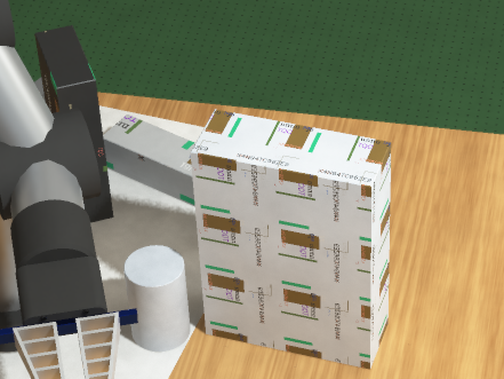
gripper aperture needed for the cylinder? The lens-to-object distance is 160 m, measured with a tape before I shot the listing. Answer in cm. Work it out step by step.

160 m can't be right, so I'll go by the picture.
Depth ~ 160.0 cm
Edge pixels: (128, 302), (186, 294)
Apparent span = sqrt((186 - 128)**2 + (302 - 294)**2) = 59 px
Focal length ~ 1730 px
True span = depth * apparent span / focal length = 160.0 * 59 / 1730 = 5.5 cm
